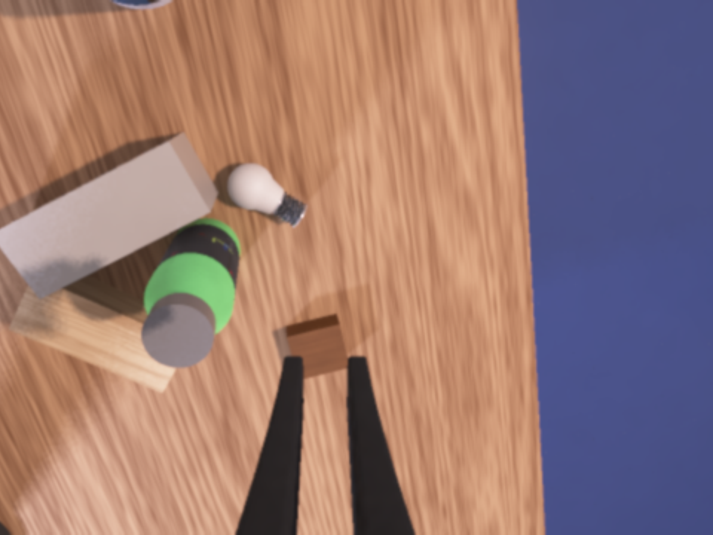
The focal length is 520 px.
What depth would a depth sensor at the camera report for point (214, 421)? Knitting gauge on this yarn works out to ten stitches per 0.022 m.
around 0.373 m
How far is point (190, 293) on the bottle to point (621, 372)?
around 1.397 m
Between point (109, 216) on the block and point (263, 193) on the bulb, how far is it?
around 0.084 m
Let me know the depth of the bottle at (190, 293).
around 0.228 m
